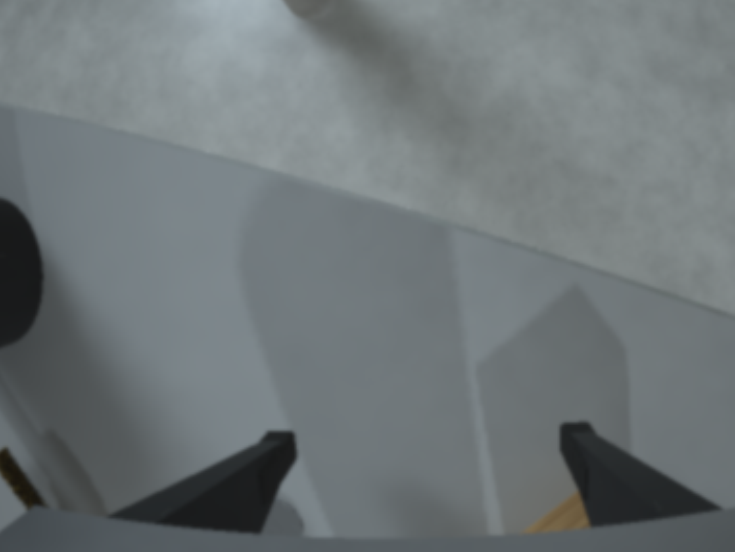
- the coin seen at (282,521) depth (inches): 8.2
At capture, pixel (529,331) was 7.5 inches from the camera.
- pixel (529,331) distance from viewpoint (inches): 7.5
